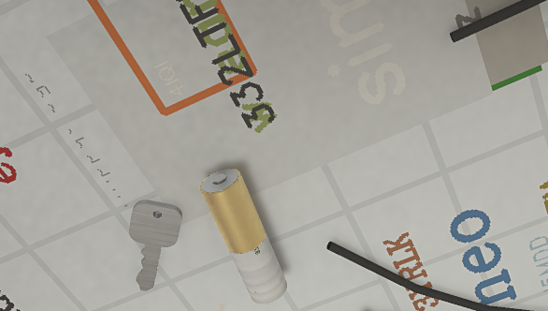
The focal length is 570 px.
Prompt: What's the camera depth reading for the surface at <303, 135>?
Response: It's about 242 millimetres away.

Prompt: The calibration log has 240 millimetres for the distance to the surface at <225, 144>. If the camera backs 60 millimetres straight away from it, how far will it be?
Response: Going by the figure you gave, it's 300 millimetres.

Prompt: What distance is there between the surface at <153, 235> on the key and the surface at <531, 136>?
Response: Straight line: 171 millimetres.

